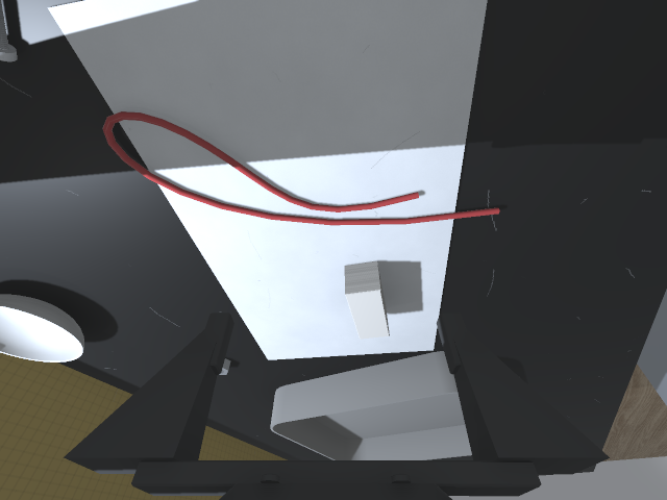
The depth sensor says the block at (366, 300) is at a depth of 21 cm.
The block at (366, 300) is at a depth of 21 cm.
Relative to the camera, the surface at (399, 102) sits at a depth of 14.6 cm.
